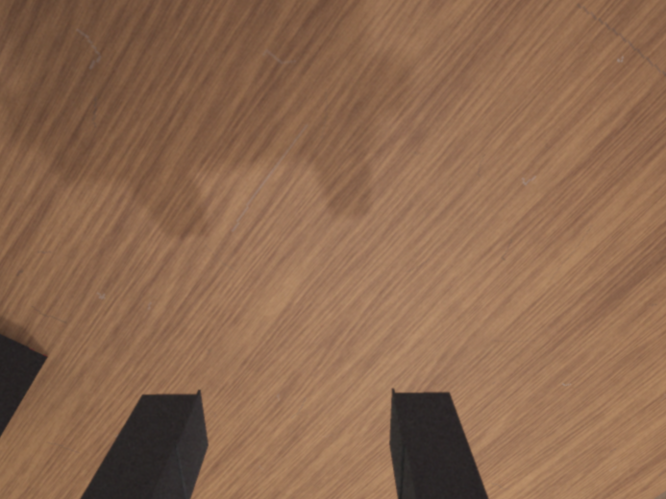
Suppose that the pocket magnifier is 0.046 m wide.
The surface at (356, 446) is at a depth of 0.246 m.
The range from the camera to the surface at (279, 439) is 0.234 m.
